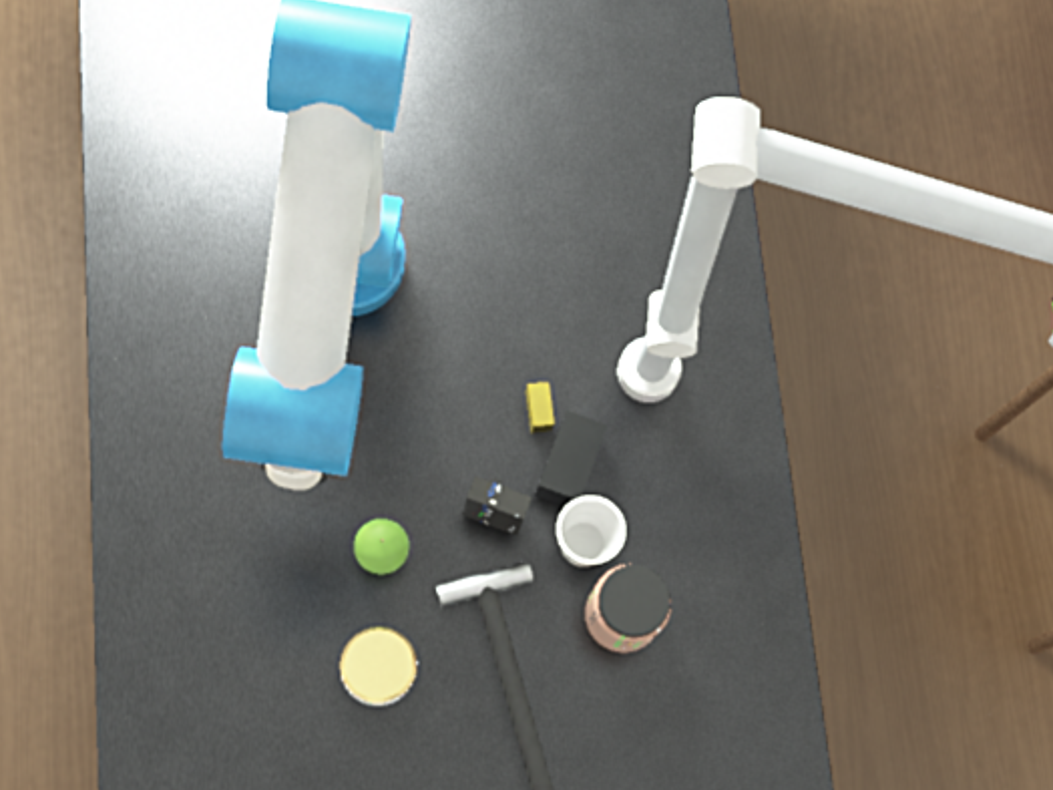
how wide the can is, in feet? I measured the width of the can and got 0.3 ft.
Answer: 0.3
